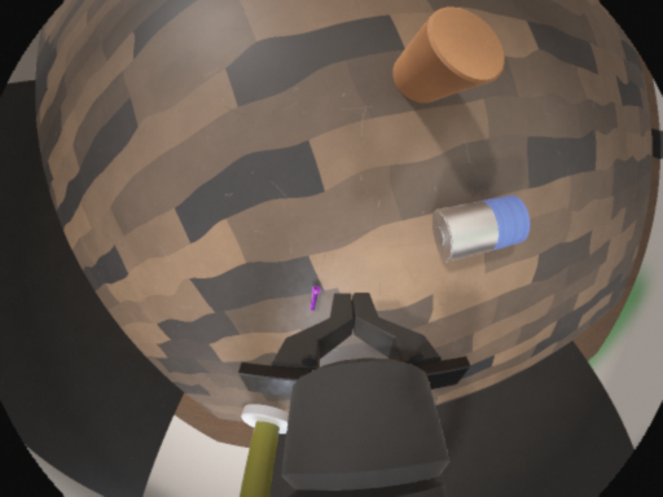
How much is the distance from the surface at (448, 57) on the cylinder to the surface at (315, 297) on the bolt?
About 0.163 m.
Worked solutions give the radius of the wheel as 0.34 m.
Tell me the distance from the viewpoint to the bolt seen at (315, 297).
About 0.166 m.
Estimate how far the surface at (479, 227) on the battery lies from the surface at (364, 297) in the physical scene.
About 0.076 m.
